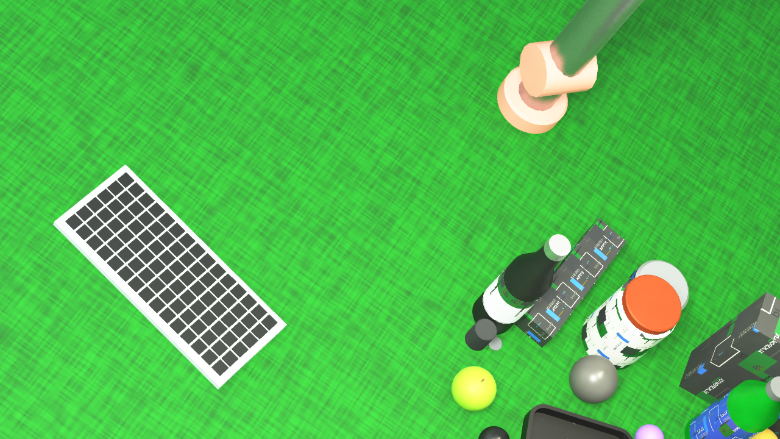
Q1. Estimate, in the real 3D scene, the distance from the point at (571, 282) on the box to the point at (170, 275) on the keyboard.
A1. approx 0.56 m

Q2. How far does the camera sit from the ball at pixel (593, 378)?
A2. 2.43 m.

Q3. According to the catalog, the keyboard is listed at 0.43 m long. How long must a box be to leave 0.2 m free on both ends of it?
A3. That comes to 0.83 m.

